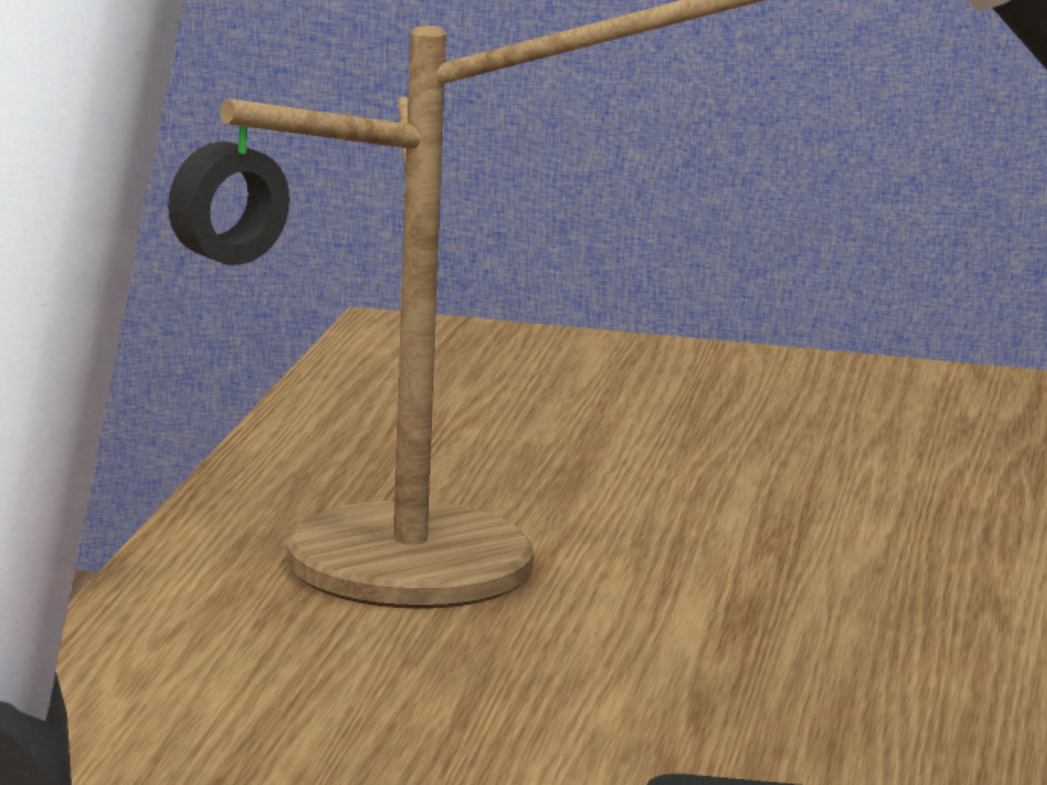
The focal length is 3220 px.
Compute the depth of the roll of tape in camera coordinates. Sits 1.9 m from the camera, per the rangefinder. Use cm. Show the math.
Distance from the camera = 190.0 cm, as given
There's nothing to calculate: the depth is 190.0 cm.
